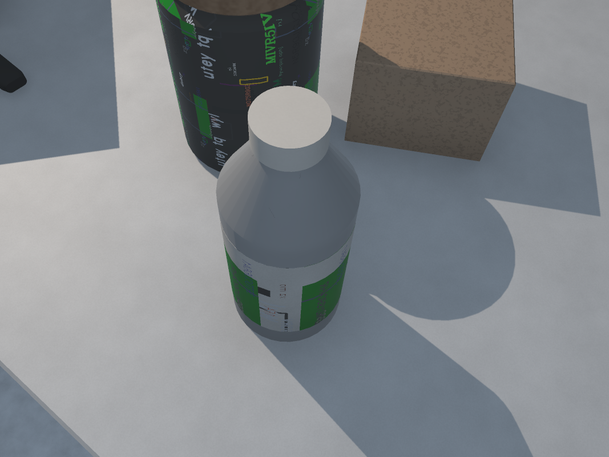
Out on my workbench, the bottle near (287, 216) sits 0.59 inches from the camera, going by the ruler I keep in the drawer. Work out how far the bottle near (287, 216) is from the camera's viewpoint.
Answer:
0.59 inches can't be right. It looks like about 8.5 inches.
